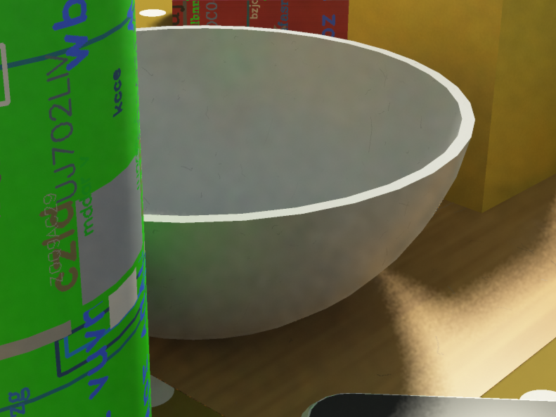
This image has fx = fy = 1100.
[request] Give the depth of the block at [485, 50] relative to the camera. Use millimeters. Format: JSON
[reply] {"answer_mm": 309}
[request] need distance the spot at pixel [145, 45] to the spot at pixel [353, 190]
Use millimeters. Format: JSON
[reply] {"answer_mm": 77}
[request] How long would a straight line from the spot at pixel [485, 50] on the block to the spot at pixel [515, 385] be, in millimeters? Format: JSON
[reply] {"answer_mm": 104}
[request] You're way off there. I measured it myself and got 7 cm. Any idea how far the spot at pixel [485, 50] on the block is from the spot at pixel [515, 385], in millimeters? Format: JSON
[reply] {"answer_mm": 70}
